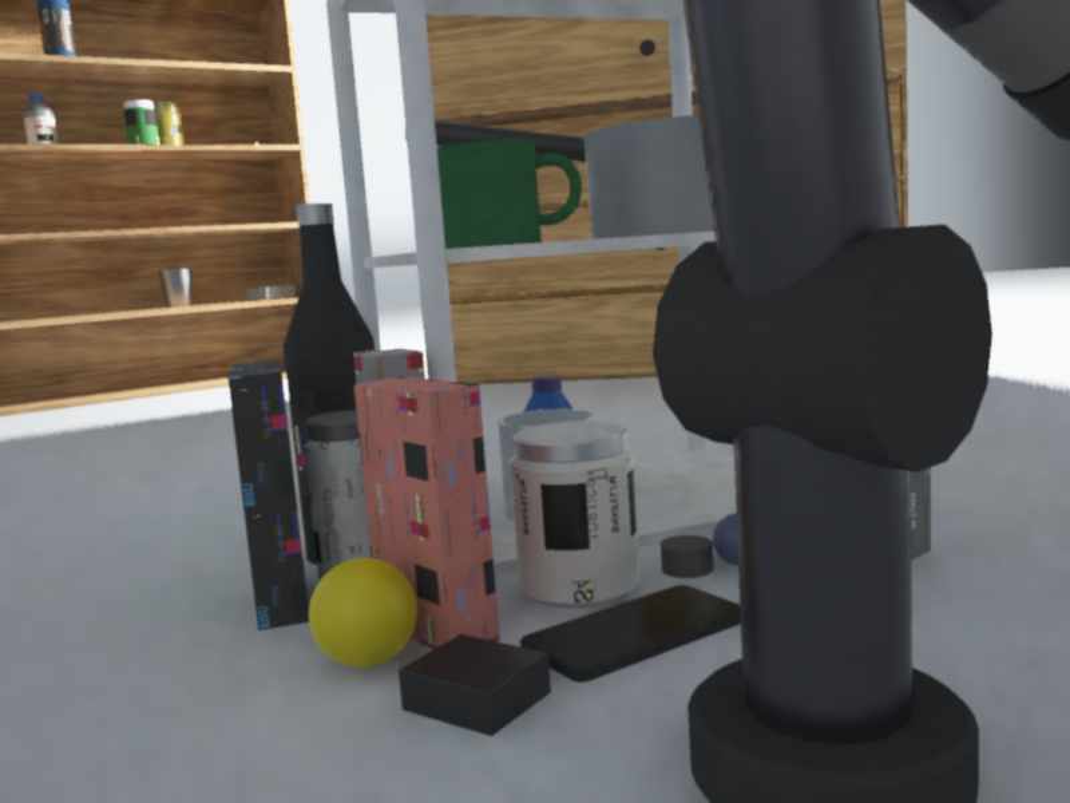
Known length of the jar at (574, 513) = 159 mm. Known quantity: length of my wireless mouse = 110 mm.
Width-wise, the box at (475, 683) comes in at 95 mm.
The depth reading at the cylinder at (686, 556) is 840 mm.
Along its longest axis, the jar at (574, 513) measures 159 mm.
